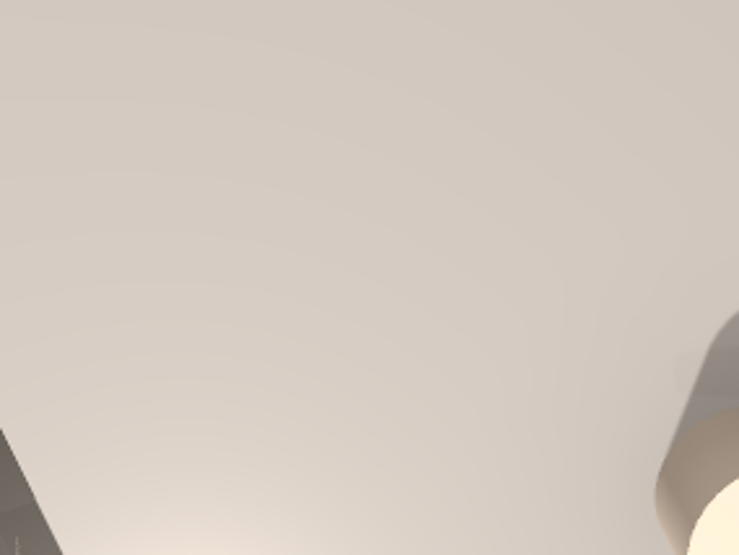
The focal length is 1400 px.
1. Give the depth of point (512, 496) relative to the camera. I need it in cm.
26.8 centimetres
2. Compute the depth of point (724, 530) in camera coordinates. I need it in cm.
24.1 centimetres
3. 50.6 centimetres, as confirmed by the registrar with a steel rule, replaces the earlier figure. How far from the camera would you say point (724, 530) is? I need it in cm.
50.6 centimetres
